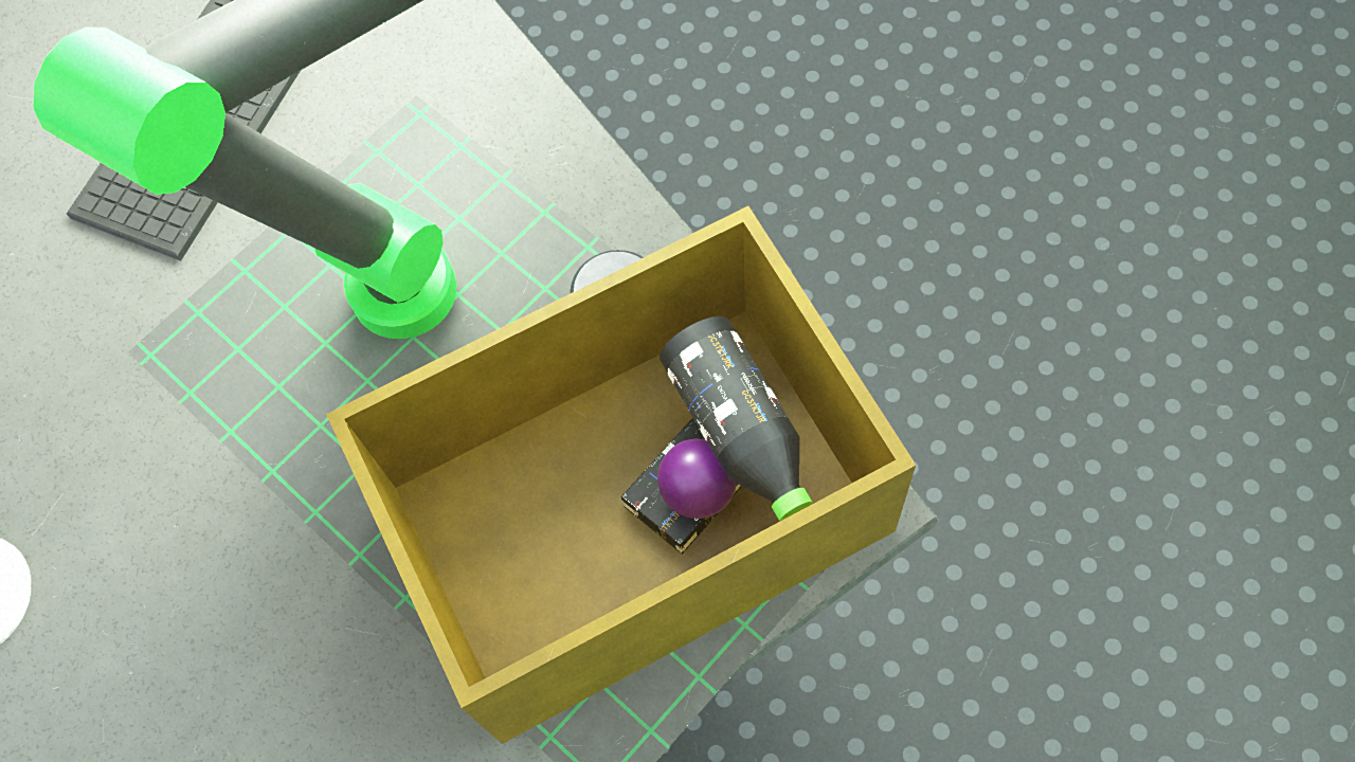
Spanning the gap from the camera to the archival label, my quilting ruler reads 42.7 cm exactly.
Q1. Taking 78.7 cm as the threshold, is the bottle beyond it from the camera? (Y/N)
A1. Y

